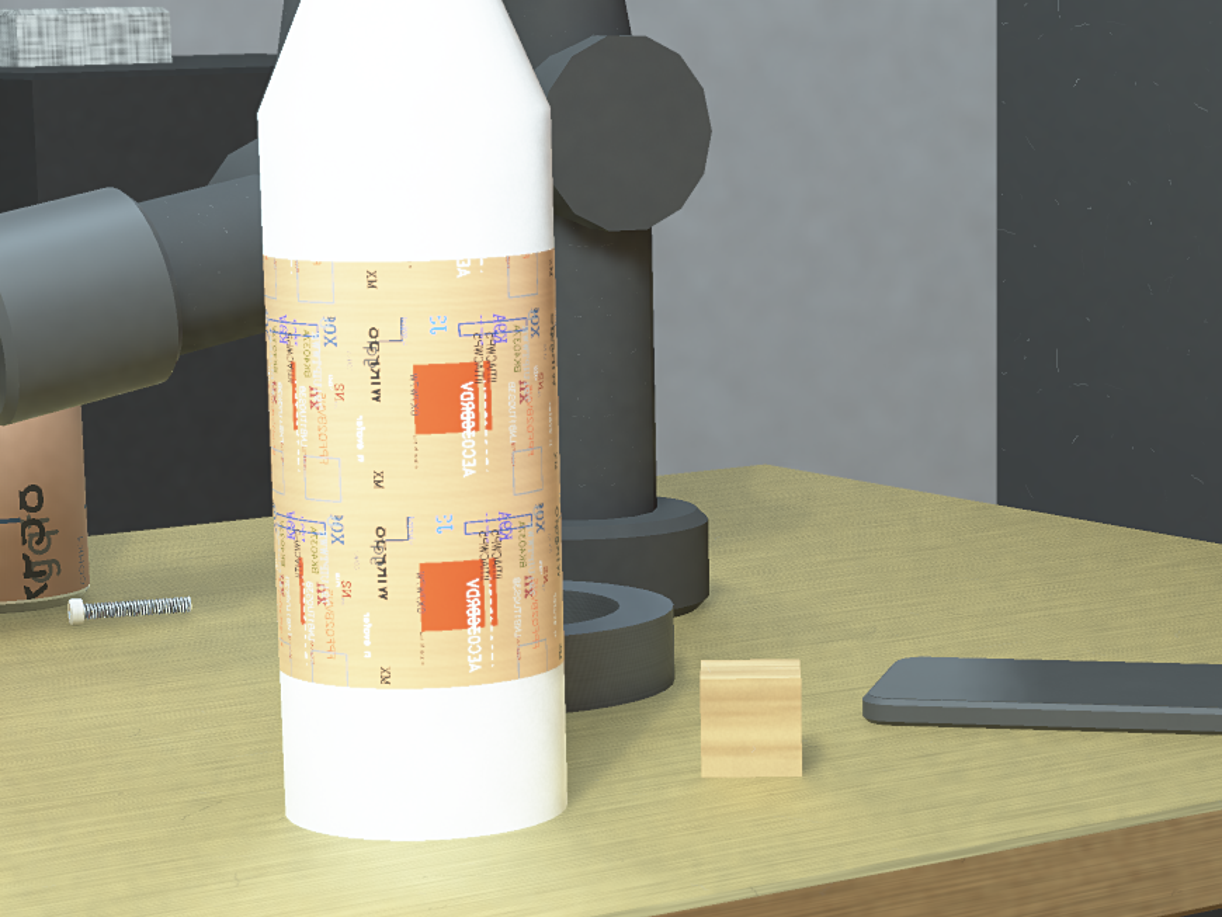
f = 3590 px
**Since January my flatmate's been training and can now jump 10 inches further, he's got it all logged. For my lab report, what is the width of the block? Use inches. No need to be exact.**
1 inch

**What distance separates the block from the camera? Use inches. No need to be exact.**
39 inches

